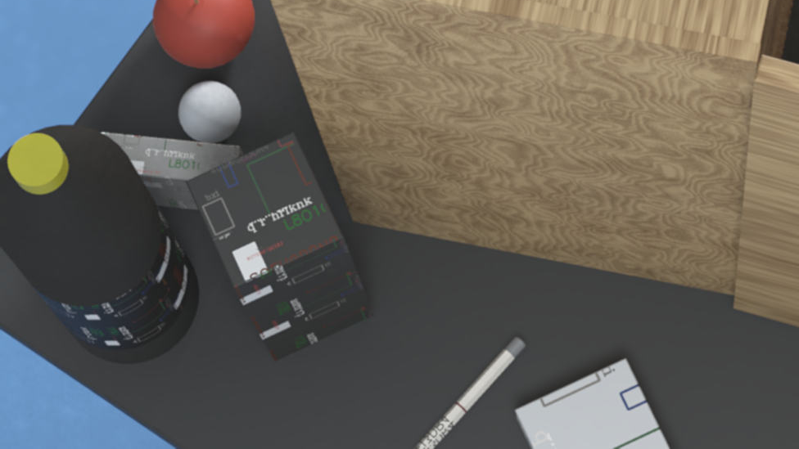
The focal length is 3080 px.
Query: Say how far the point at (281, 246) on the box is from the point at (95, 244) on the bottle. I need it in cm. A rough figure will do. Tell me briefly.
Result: They're about 11 cm apart.
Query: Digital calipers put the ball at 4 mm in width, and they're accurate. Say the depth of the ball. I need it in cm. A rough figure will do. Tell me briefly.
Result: 196 cm from the camera.
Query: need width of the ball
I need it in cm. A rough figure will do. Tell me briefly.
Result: About 4 cm, going by the photo. Is 4 mm a typo?
